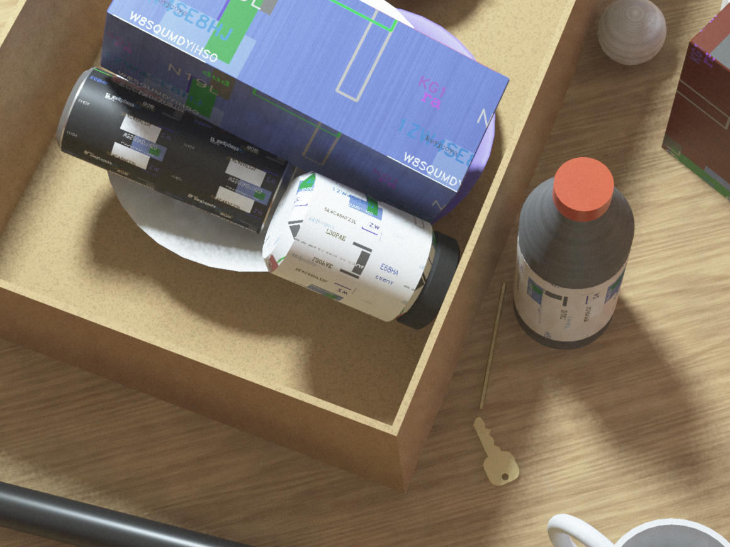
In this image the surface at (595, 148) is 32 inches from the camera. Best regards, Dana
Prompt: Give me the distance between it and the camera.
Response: 32 inches

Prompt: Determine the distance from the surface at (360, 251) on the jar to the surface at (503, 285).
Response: around 5 inches

